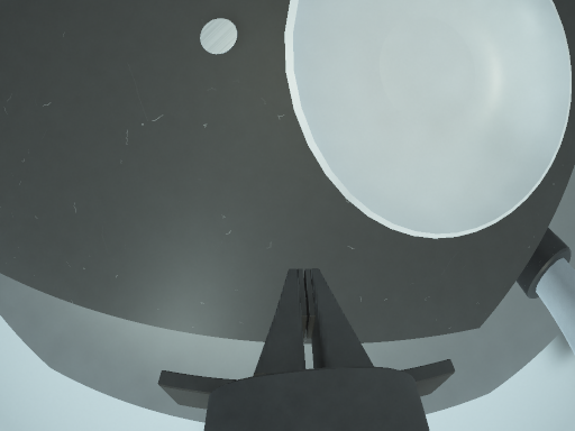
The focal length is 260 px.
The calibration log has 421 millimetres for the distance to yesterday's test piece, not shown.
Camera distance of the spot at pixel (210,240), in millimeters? The depth of the spot at pixel (210,240) is 189 millimetres.
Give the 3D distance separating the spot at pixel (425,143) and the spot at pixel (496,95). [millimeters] The Euclidean distance from the spot at pixel (425,143) to the spot at pixel (496,95) measures 67 millimetres.
